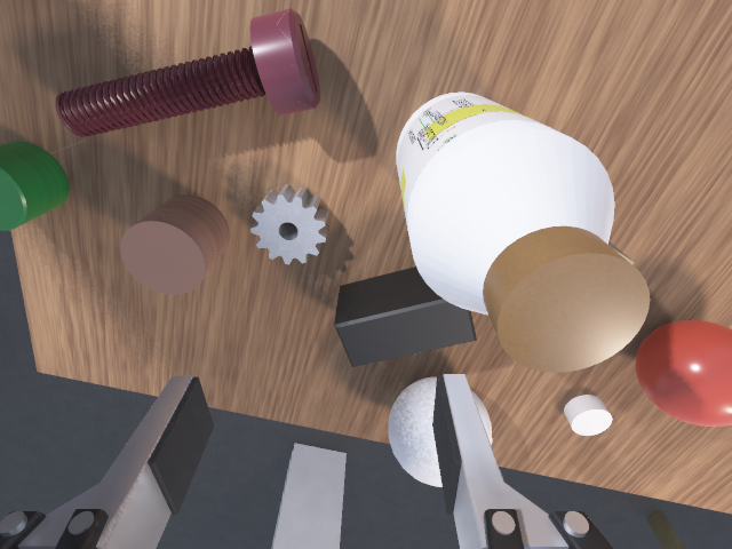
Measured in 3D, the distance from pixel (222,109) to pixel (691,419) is 11.9 inches.
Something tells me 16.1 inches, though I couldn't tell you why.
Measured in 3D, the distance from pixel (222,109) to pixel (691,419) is 11.9 inches.
